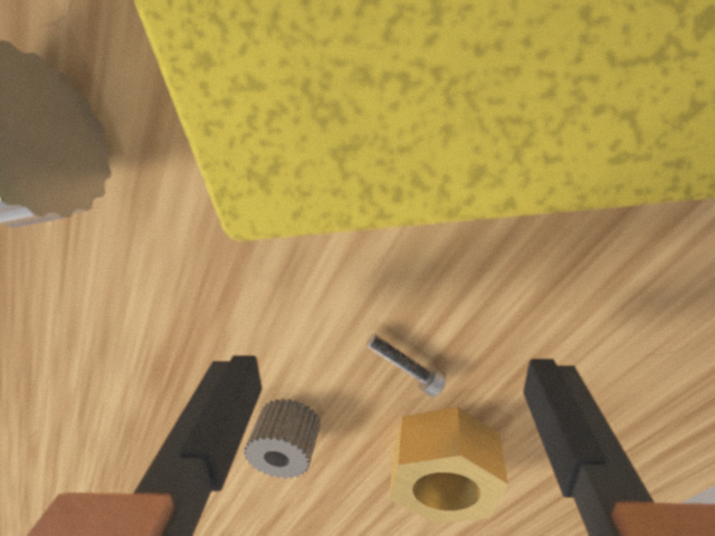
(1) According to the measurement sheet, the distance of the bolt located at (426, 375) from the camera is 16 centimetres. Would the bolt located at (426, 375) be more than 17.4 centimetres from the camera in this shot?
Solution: no
